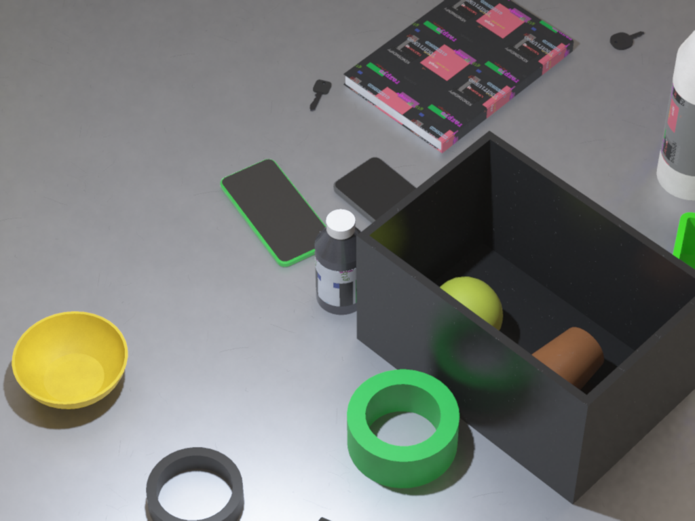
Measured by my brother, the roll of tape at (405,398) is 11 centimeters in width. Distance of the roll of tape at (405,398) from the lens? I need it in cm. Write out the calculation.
Physical size = 11.0 cm (given)
Edges: (347, 429), (458, 429)
Apparent size = 458 - 347 = 111 px
Focal length ≈ 1970 px
Depth = focal length · physical size / apparent size = 1970 · 11.0 / 111 = 195.2 cm
